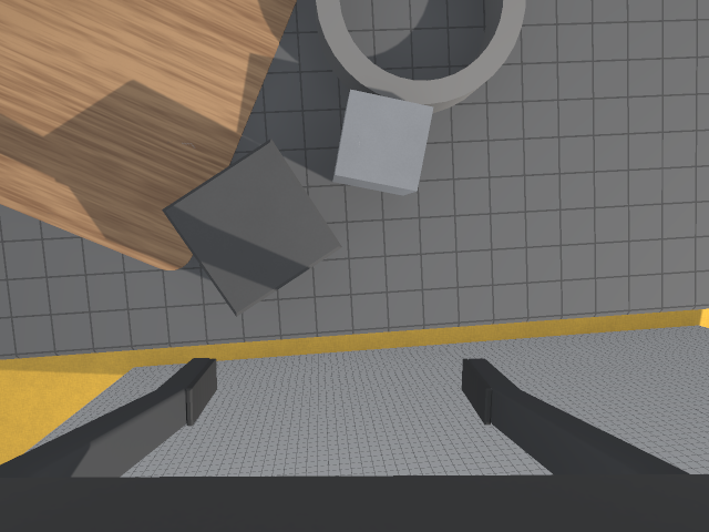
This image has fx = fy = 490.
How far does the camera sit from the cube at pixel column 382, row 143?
Approximately 217 mm.
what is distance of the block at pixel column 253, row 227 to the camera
Approximately 200 mm.
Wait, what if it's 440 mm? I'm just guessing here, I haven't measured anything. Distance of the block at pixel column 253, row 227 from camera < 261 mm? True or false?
True.
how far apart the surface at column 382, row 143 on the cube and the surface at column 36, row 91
Approximately 171 mm.
